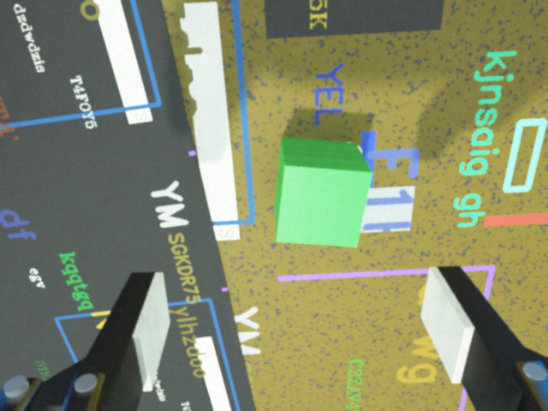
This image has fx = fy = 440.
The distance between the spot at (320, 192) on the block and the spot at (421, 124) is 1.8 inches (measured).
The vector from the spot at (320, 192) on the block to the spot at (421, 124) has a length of 1.8 inches.
